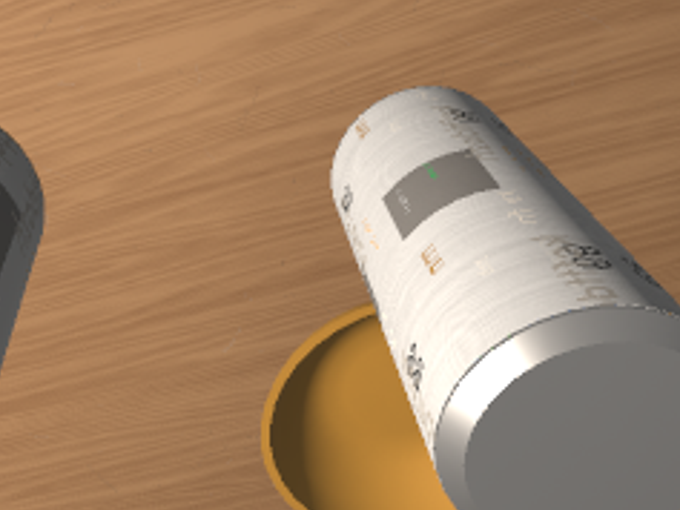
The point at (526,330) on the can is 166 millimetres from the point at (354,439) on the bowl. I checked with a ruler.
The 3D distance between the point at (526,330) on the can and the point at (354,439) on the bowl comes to 166 millimetres.
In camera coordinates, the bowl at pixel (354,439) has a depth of 307 millimetres.
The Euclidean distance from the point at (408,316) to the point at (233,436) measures 142 millimetres.
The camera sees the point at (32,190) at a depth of 239 millimetres.
